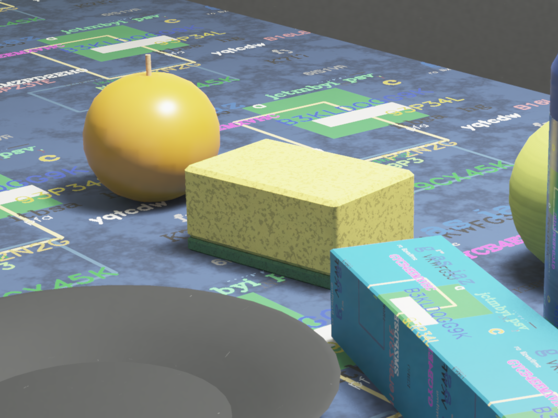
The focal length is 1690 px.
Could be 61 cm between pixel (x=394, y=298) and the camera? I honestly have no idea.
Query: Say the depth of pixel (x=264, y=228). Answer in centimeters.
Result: 72.4 centimeters
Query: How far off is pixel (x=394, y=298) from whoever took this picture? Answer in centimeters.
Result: 59.8 centimeters
